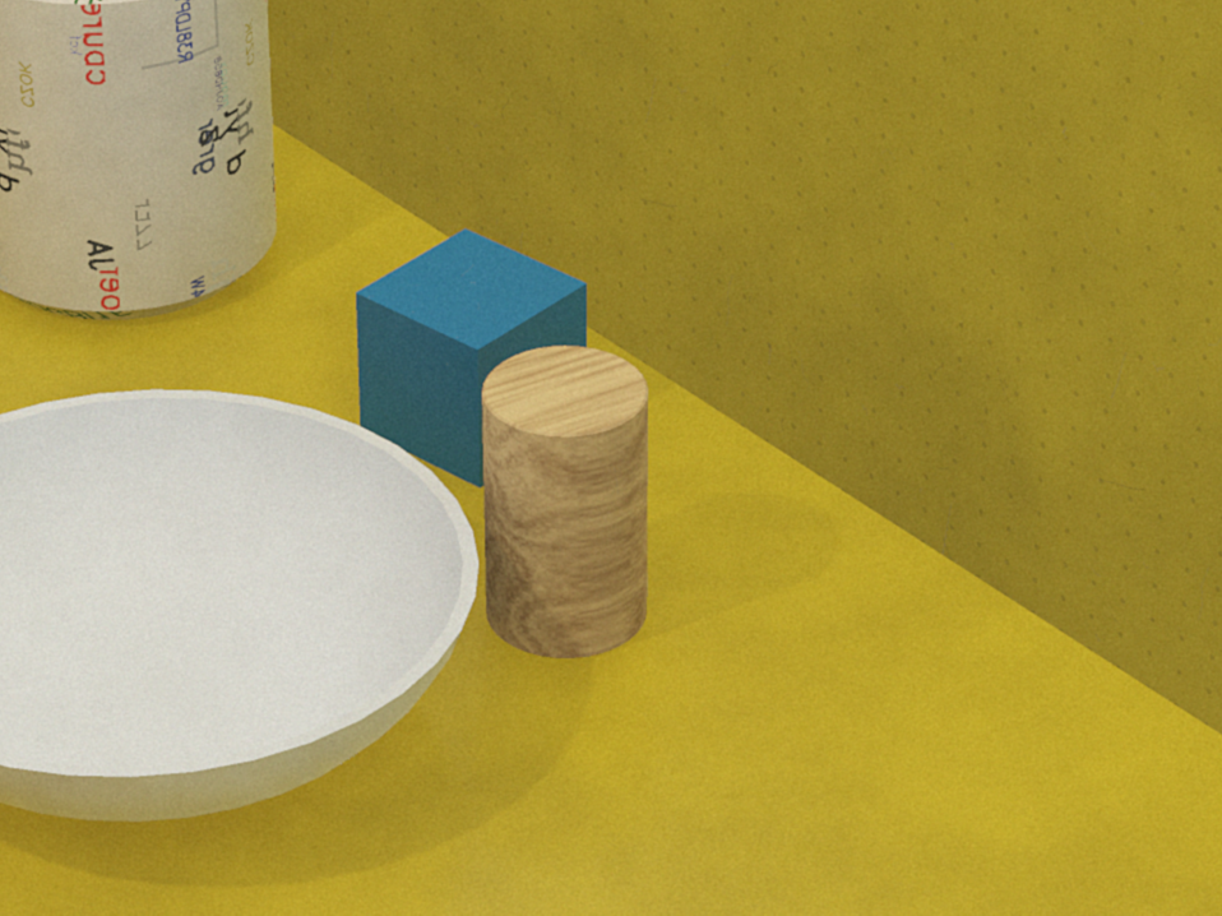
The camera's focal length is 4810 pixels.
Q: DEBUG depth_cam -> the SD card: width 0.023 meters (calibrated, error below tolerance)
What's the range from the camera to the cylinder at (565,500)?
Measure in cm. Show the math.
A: Real size ≈ 3.2 cm
Opposite edges: (485, 502), (647, 502)
Size in pixels = 647 - 485 = 162 px
Distance from the camera = focal length * real size / size in pixels = 4810 * 3.2 / 162 = 95.0 cm
